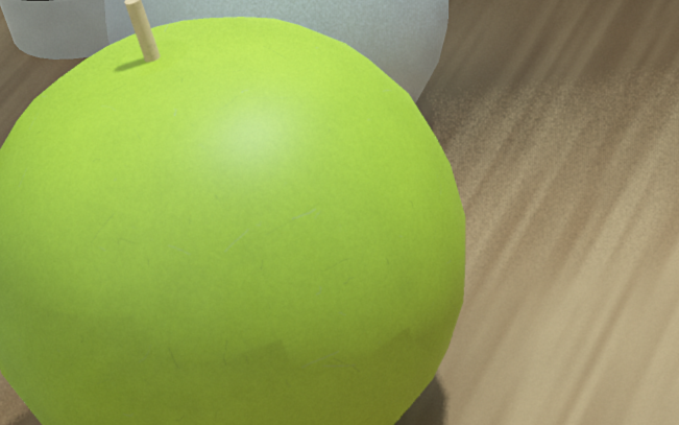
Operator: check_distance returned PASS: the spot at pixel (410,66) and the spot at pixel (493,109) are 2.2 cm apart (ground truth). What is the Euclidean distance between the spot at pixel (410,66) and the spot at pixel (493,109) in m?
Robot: Straight line: 0.022 m.
